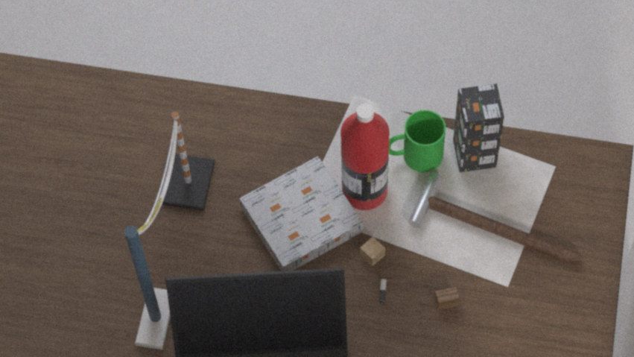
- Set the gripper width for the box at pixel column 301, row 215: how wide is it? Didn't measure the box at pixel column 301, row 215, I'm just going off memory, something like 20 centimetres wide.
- 18 centimetres.
